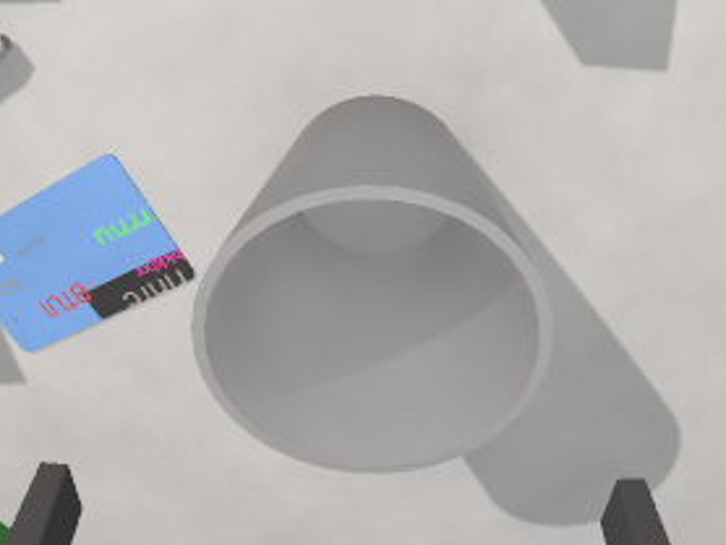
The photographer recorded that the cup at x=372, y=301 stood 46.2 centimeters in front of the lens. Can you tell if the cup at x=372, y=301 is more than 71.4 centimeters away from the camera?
No.
